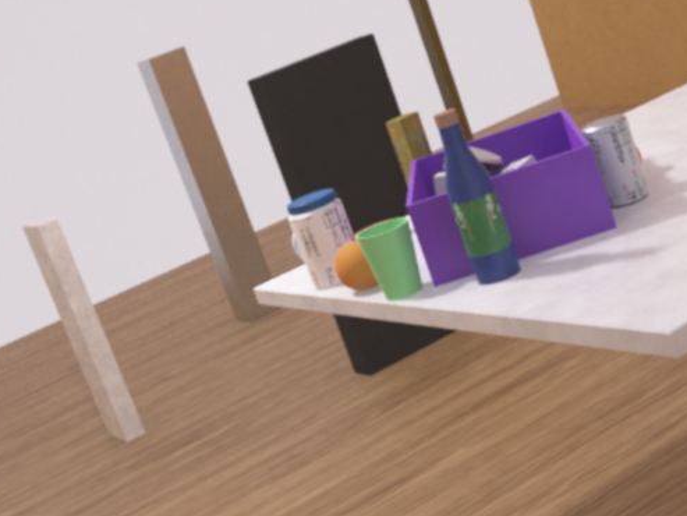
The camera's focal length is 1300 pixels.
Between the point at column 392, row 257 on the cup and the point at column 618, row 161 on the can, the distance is 0.35 m.
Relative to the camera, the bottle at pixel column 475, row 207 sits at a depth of 1.69 m.
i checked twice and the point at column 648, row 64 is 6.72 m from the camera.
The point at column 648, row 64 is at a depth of 6.72 m.
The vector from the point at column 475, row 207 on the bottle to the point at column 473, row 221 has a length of 0.02 m.
